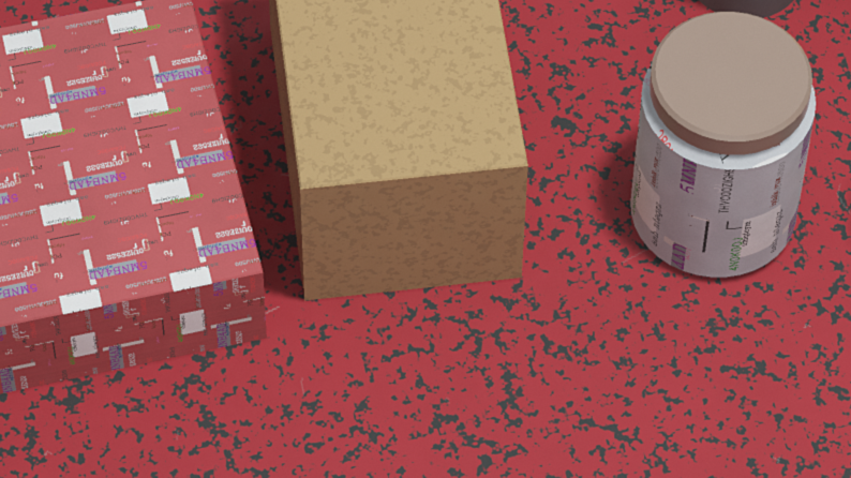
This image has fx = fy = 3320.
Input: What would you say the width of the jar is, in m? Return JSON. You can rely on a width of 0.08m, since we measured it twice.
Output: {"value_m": 0.08}
